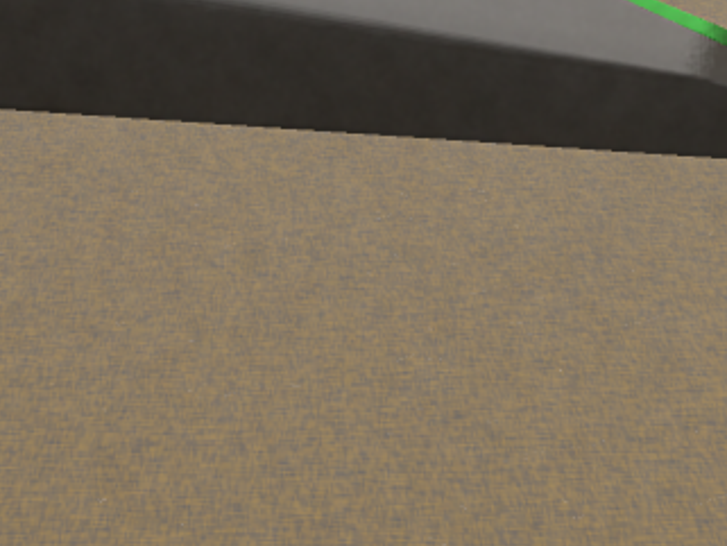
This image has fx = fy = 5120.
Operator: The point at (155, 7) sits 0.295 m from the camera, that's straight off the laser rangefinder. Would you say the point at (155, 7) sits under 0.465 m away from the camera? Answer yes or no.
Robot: yes
